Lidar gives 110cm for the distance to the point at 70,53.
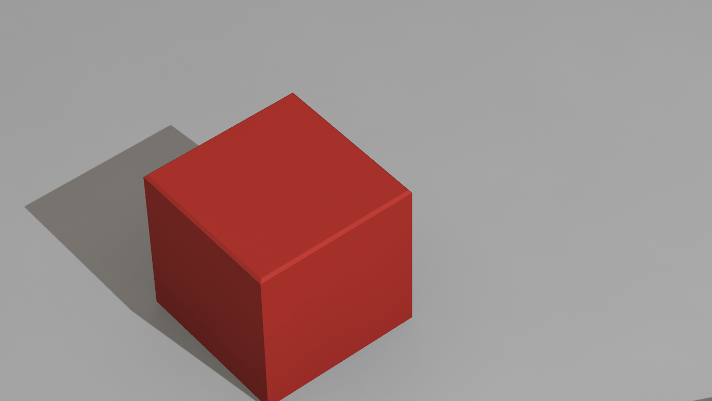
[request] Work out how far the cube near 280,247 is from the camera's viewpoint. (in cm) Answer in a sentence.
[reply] The depth is 92.1 centimeters.
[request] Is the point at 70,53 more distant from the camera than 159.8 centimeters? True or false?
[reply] false
